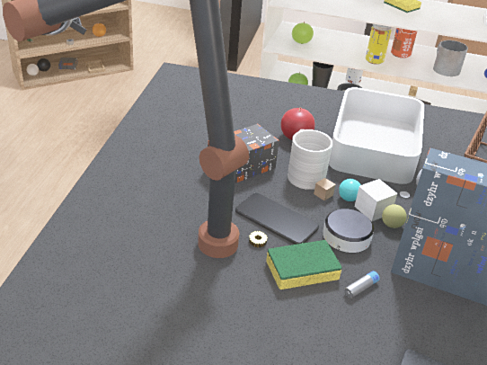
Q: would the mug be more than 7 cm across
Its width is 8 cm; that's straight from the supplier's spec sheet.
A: Yep.
